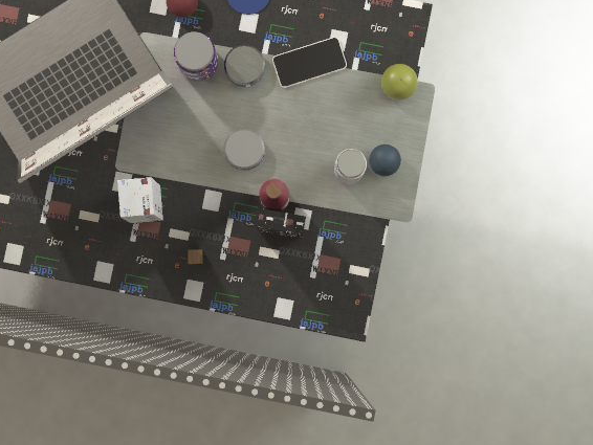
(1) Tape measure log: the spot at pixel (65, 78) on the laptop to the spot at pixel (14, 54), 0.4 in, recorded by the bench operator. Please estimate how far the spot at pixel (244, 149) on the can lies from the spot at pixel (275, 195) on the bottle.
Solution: 0.8 feet
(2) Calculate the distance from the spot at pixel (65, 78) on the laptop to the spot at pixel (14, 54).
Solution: Roughly 0.4 feet. The 0.4 in figure must have the wrong number or unit.
